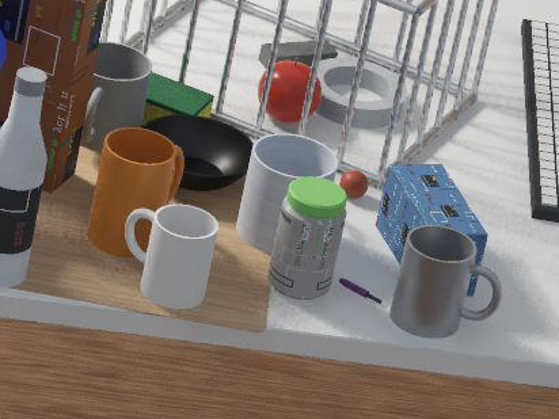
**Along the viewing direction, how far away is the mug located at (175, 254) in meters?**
4.8 m

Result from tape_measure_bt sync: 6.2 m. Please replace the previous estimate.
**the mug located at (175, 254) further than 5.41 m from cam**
yes

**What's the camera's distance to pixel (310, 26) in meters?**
6.95 m

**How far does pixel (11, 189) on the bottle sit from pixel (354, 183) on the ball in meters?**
0.61 m

